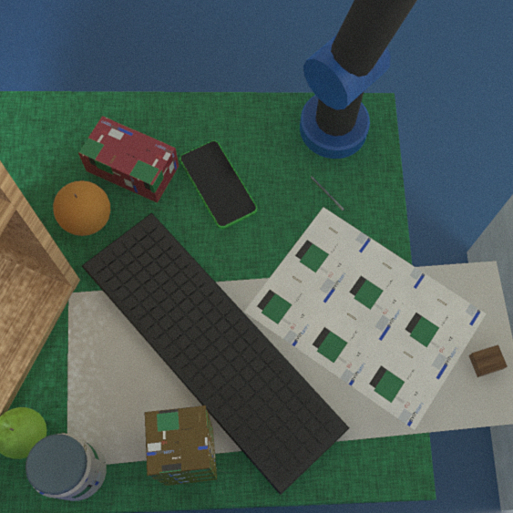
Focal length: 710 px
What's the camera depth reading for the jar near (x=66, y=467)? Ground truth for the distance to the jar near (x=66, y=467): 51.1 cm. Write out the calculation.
Depth = 51.1 cm (as stated)
There's nothing to calculate: the depth is 51.1 cm.
